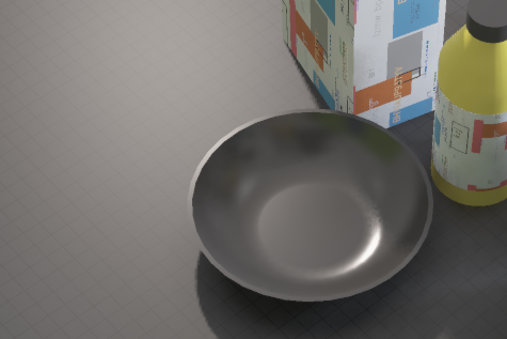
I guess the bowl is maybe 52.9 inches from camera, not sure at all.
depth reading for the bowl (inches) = 41.9
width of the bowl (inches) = 5.9
